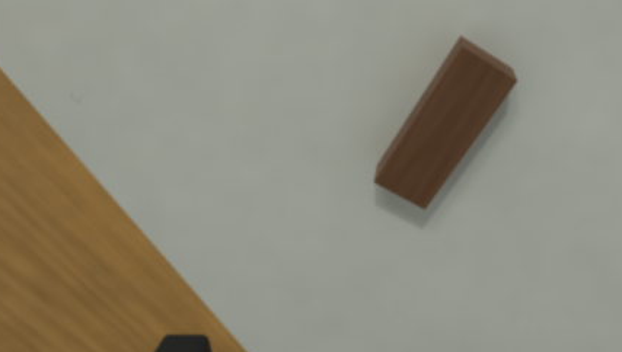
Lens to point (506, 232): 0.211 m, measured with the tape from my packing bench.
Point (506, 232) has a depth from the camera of 0.211 m.
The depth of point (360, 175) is 0.212 m.
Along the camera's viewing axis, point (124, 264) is 0.25 m out.
